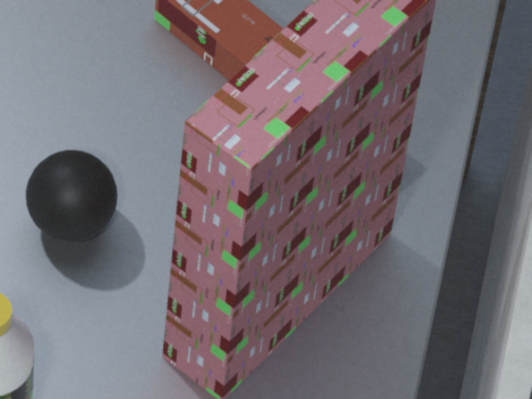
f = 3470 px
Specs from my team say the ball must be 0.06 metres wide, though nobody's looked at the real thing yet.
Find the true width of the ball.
0.07 metres
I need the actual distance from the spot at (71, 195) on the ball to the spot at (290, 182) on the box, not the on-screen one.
0.24 metres
